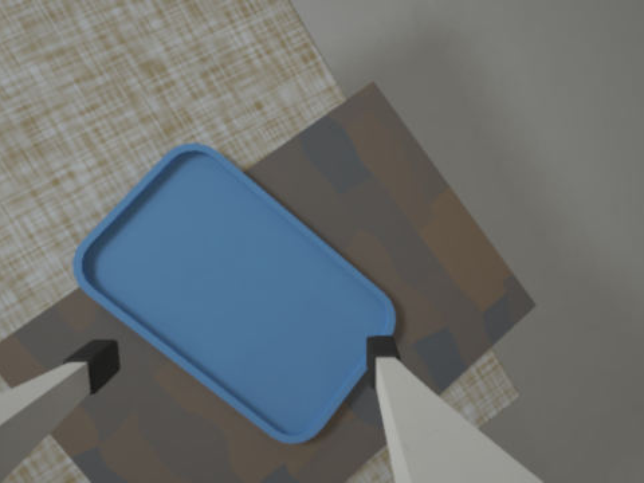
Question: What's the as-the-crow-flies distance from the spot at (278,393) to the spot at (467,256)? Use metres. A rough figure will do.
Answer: My estimate is 0.22 m.

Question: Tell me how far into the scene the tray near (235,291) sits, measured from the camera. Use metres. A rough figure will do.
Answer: Estimated at 0.39 m.

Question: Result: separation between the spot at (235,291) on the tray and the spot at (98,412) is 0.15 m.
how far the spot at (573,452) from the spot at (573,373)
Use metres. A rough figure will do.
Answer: 0.25 m

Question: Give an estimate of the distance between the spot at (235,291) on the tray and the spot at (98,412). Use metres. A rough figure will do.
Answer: It comes to 0.15 m.

